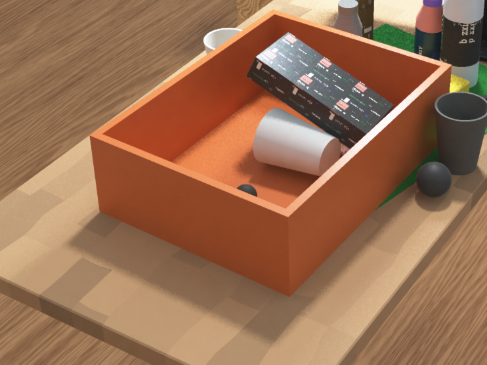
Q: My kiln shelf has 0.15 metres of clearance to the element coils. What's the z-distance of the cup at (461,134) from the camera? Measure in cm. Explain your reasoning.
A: True span: about 6.3 cm
Edge pixels: (436, 133), (484, 133)
Apparent span = 484 - 436 = 48 px
Focal length: about 1130 px
Distance = focal length * true span / apparent span = 1130 * 6.3 / 48 = 148.3 cm
